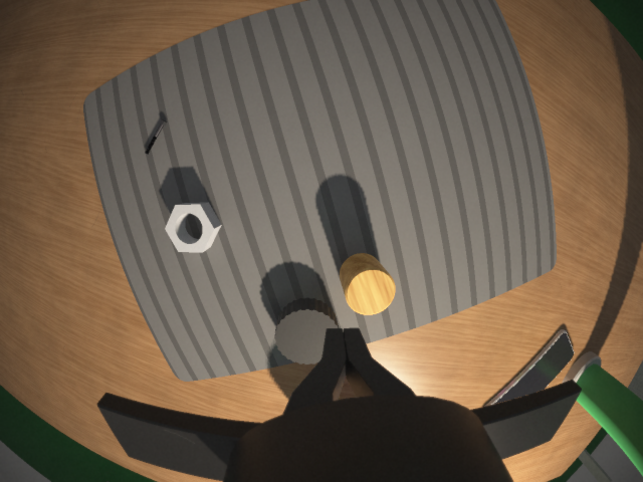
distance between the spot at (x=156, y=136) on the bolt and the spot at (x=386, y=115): 198 mm.
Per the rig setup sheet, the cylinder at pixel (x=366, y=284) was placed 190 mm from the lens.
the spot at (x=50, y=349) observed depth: 240 mm.
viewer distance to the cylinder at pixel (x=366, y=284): 190 mm.
